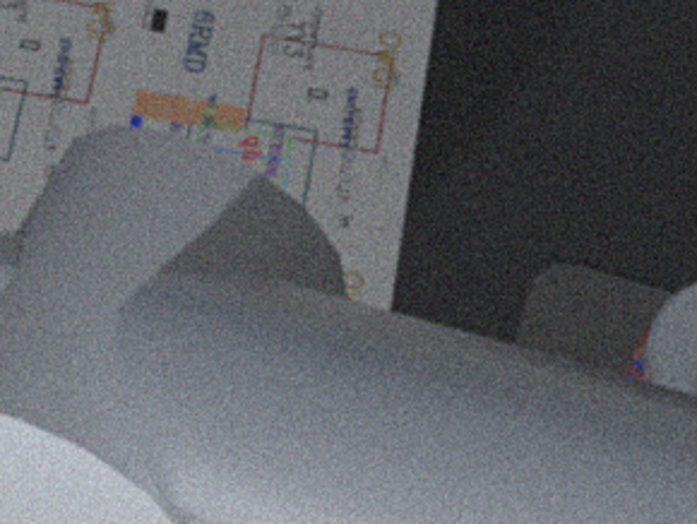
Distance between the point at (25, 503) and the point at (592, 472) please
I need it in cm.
24.3 centimeters.
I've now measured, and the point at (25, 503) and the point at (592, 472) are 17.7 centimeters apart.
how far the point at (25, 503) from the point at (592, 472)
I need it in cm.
17.7 centimeters.
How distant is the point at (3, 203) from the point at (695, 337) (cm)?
74.8 centimeters.
